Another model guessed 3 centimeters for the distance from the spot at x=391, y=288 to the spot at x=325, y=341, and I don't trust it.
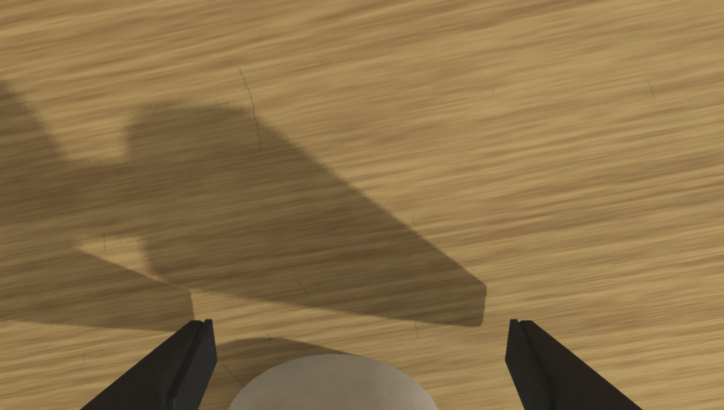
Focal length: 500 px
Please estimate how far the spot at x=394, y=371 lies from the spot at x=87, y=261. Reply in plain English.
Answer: Somewhere around 7.6 centimeters.
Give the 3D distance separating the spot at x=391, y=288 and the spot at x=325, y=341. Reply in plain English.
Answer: Straight line: 2.1 centimeters.
